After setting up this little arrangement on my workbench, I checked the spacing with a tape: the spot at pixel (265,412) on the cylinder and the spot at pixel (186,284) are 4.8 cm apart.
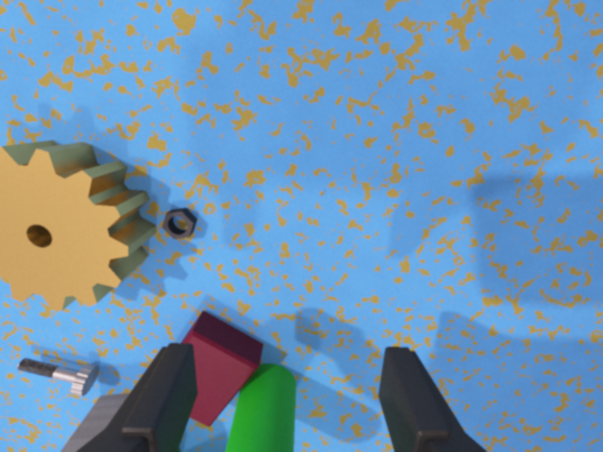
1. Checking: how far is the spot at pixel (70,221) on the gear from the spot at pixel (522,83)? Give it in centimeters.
~12.5 centimeters.
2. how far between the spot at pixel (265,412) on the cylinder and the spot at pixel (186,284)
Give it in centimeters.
4.8 centimeters.
